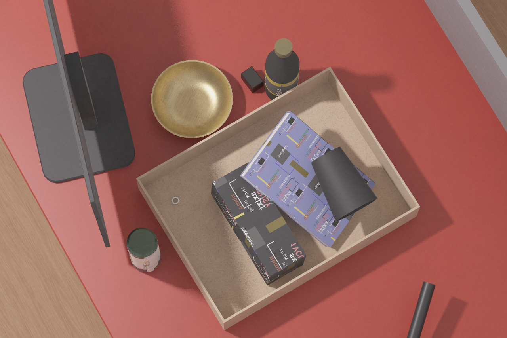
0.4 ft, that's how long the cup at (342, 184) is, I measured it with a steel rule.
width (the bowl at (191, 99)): 0.5 ft
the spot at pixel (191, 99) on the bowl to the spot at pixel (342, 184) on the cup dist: 1.2 ft
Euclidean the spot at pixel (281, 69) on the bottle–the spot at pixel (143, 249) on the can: 1.4 ft
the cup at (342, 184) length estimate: 0.4 ft
